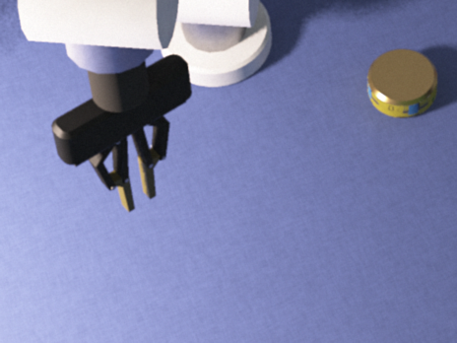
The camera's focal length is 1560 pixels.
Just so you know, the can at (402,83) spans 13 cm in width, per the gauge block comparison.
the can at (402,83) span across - 13 cm
